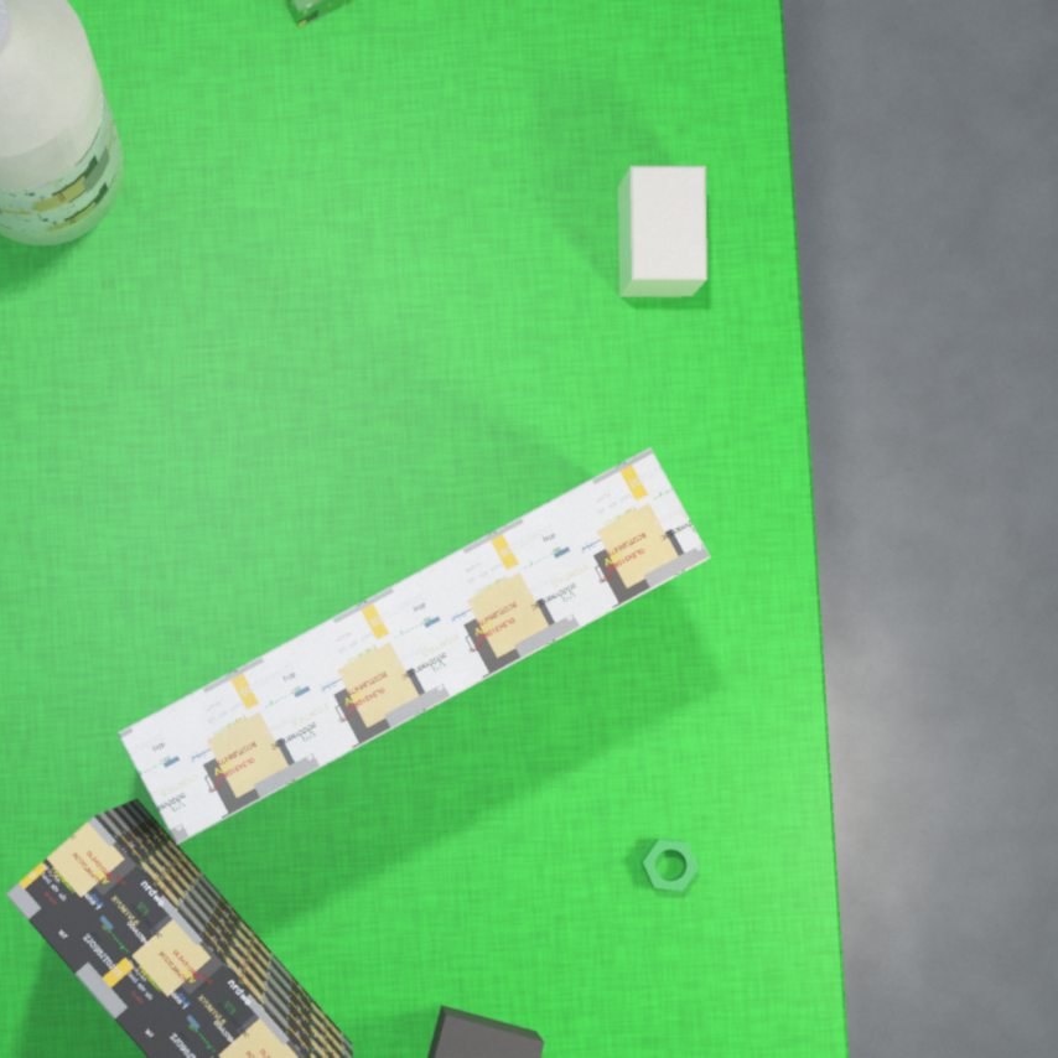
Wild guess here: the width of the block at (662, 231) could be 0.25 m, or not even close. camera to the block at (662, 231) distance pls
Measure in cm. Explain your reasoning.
Physical size ≈ 4.5 cm
Endpoints: (618, 231), (705, 231)
Size in the image = 705 - 618 = 87 px
Focal length ≈ 2760 px
Distance from the camera = focal length · physical size / size in the image = 2760 · 4.5 / 87 = 142.8 cm
